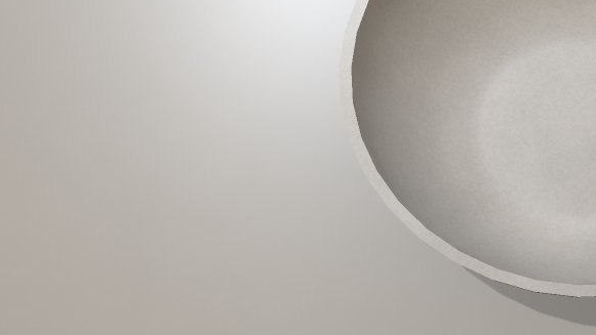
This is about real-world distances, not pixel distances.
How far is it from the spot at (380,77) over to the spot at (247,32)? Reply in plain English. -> Estimated: 1.8 inches.
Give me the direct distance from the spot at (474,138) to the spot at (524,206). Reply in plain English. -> That's roughly 0.9 inches.
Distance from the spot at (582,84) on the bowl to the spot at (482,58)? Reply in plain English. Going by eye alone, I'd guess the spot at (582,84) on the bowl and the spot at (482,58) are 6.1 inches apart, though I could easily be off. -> approx 1 inch
